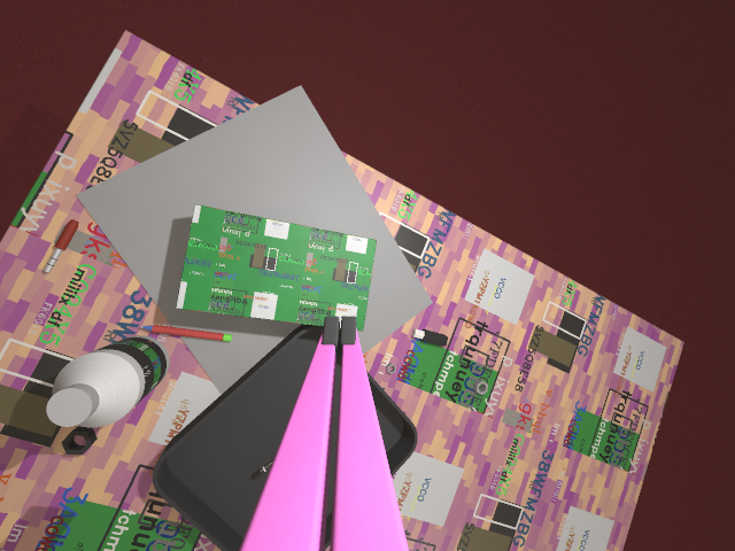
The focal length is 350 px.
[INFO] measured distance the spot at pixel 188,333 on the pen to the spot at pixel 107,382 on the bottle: 12.7cm
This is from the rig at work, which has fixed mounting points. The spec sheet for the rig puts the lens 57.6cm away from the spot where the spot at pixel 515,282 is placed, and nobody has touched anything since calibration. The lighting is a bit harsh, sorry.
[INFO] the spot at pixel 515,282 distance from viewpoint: 57.6cm
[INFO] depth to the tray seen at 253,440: 45.5cm
